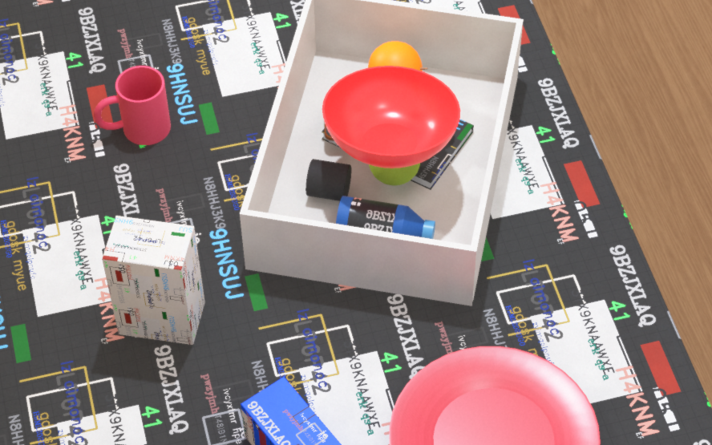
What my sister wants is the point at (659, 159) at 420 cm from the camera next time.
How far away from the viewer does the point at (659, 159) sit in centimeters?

The point at (659, 159) has a depth from the camera of 341 cm.

